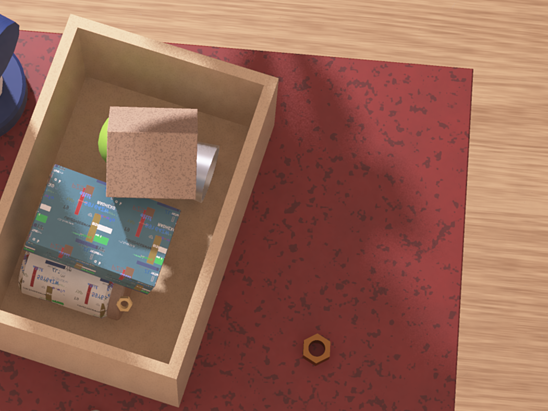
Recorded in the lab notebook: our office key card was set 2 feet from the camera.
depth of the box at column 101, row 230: 7 feet
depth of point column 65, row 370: 8 feet
